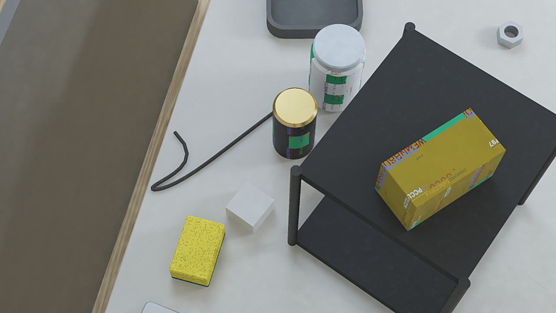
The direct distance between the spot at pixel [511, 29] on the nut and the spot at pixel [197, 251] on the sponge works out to 0.646 meters.
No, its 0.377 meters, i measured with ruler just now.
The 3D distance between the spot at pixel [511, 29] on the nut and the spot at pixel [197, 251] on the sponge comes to 0.377 meters.
